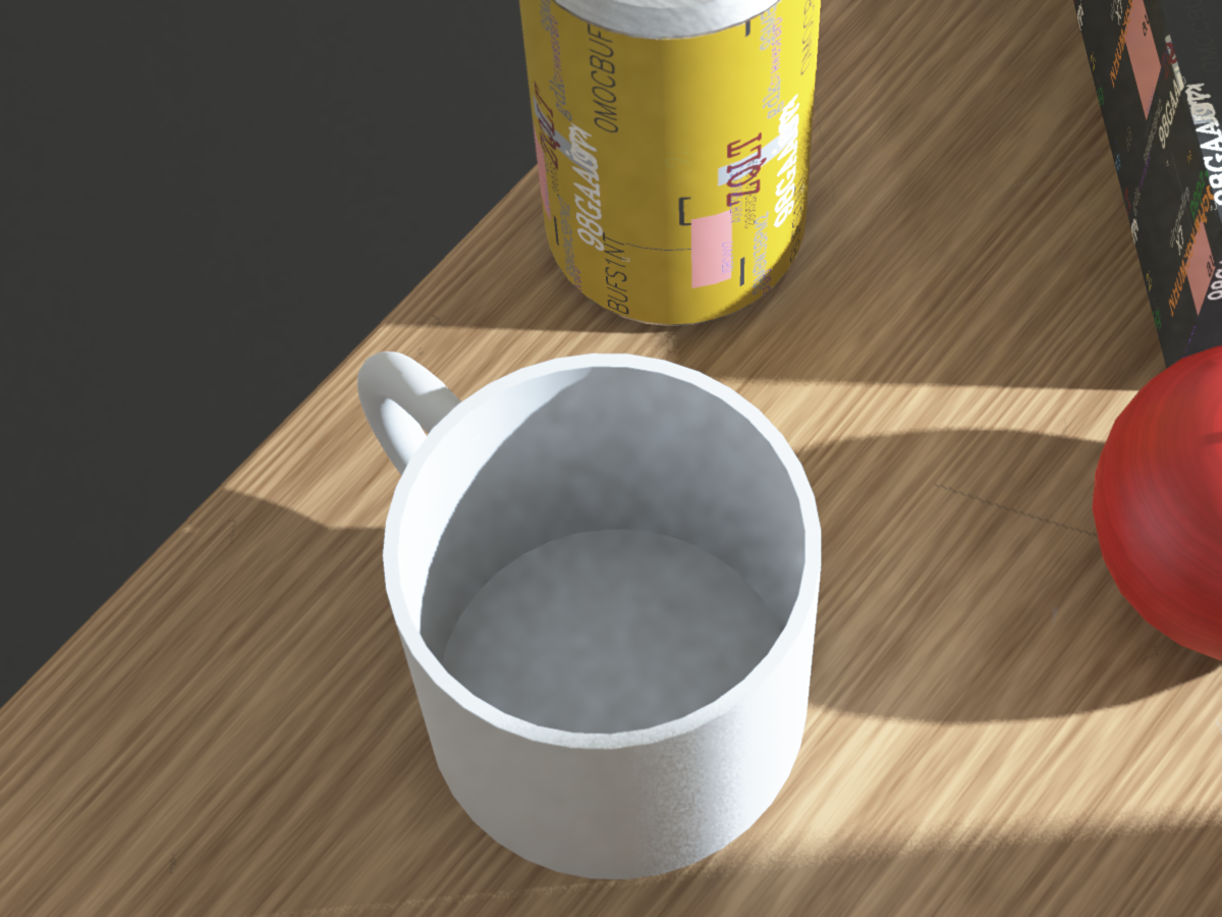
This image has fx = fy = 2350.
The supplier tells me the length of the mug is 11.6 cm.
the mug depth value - 54.4 cm
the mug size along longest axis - 11.6 cm
